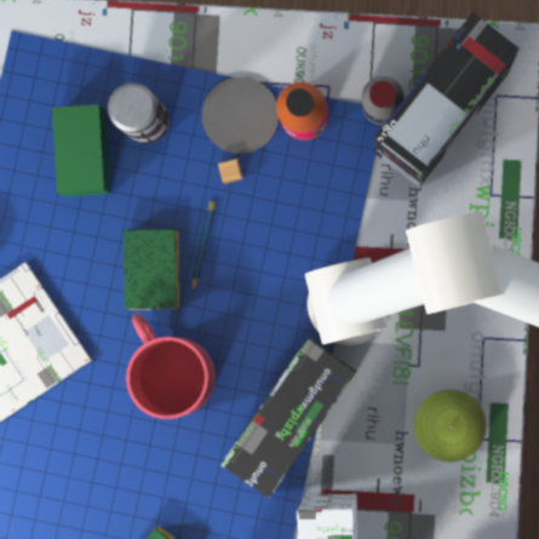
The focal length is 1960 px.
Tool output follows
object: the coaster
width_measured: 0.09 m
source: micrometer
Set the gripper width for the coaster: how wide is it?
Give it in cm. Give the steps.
Actual size ~ 9.0 cm (as stated)
No estimate is needed, so the answer is 9.0 cm.
